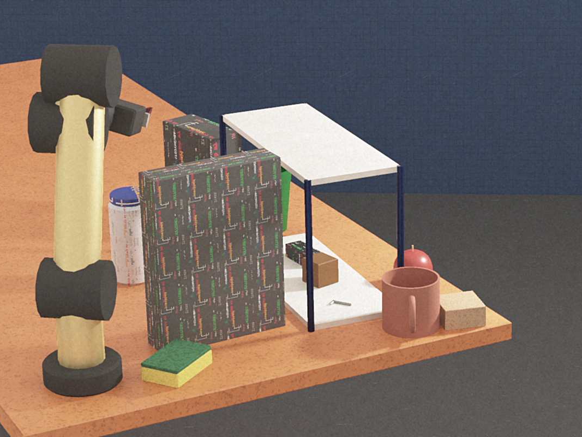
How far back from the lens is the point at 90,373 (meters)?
Roughly 2.51 metres.
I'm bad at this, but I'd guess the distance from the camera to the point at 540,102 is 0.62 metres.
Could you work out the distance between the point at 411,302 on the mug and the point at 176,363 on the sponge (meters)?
Around 0.37 metres.
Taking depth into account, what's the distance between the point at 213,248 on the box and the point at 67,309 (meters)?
approx 0.26 metres
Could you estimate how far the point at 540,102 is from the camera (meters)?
I'd say 5.92 metres.
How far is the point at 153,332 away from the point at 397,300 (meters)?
Roughly 0.37 metres in a straight line.
